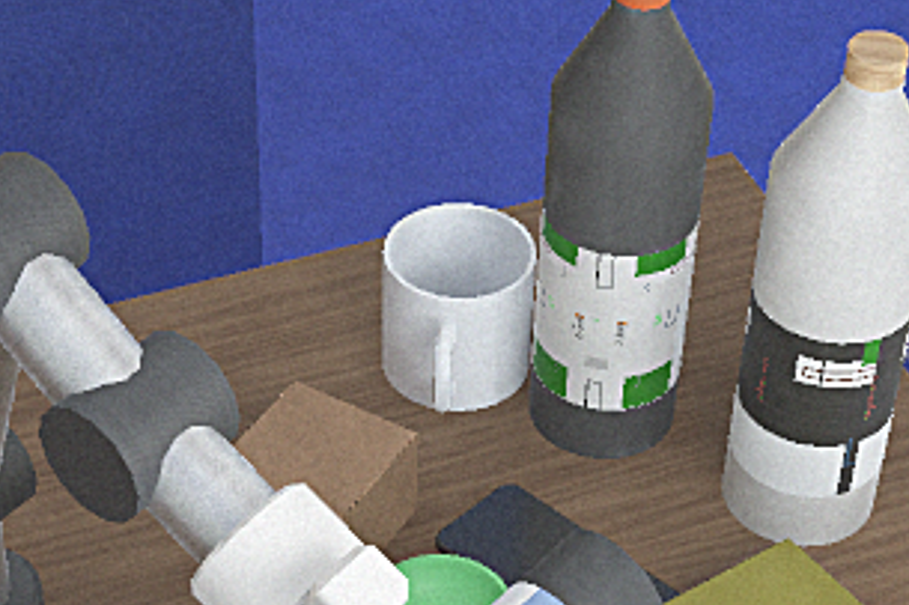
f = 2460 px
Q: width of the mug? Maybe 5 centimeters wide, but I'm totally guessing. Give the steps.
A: Distance ≈ 145.5 cm
Endpoints: (382, 303), (531, 310)
Span in the image = sqrt((531 - 382)^2 + (310 - 303)^2) = 149 px
Real span = distance * span in the image / focal length = 145.5 * 149 / 2460 = 8.8 cm
